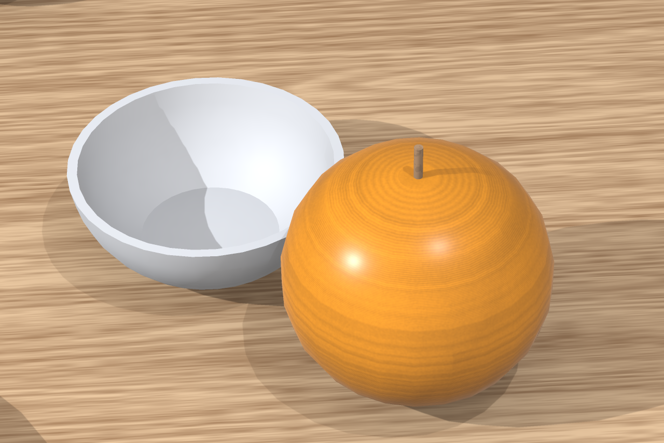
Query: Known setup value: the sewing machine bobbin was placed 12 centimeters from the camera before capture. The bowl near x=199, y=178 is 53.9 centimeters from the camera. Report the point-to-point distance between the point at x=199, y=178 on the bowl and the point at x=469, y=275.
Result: I get 10.3 centimeters.
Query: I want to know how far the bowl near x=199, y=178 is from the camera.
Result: The depth is 53.9 centimeters.
